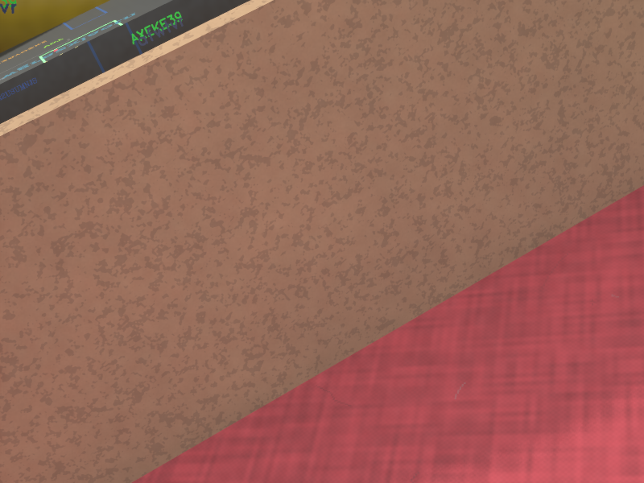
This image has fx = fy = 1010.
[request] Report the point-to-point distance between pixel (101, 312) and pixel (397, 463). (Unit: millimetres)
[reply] Around 93mm.
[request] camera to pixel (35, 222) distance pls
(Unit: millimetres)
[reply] Roughly 256mm.
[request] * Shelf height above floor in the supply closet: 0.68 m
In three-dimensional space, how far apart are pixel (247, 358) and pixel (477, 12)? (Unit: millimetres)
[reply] approx 122mm
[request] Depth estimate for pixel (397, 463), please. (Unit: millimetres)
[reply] The depth is 285mm.
